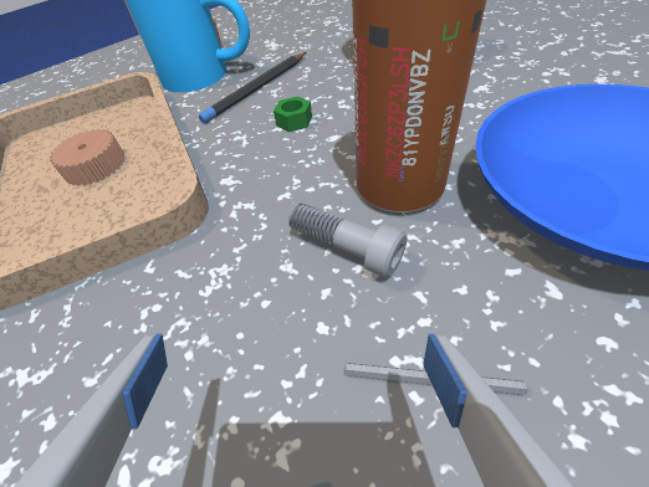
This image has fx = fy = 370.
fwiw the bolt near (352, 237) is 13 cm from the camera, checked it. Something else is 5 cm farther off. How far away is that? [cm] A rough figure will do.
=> 18
